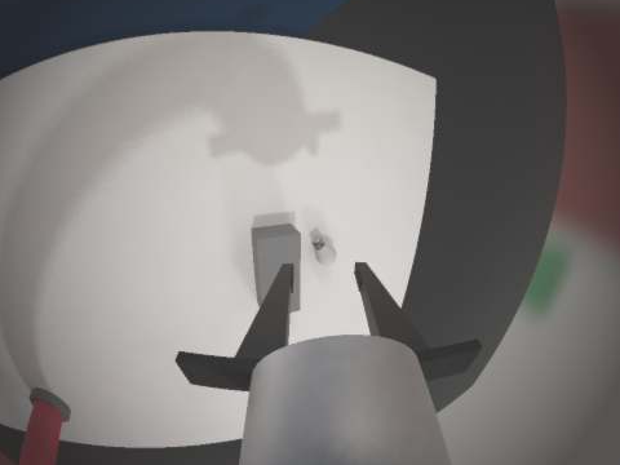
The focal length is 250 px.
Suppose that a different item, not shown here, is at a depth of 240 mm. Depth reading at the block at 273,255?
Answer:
243 mm
